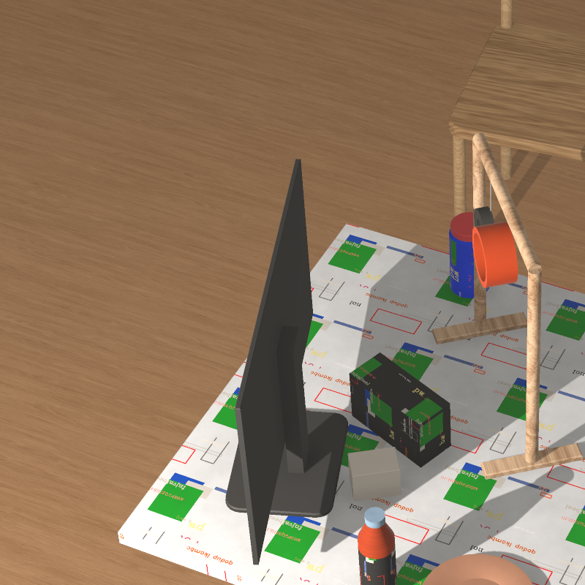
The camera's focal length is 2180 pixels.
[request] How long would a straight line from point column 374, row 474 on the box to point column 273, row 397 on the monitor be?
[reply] approx 0.22 m
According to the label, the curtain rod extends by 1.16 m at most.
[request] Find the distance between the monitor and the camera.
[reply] Its depth is about 3.27 m.
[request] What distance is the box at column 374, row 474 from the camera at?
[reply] 3.37 m or so.
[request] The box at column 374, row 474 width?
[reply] I'd estimate 0.08 m.
